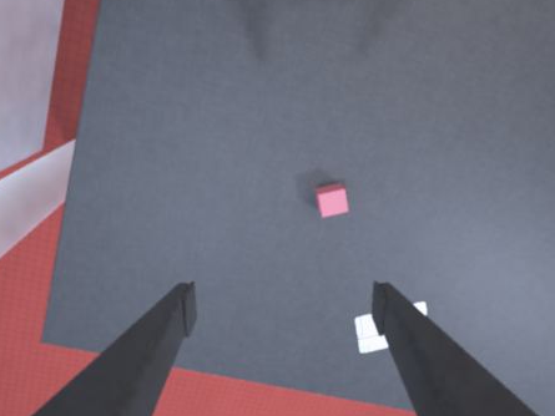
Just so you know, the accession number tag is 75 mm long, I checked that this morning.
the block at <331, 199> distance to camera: 408 mm
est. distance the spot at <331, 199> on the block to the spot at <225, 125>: 125 mm
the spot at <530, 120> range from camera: 419 mm
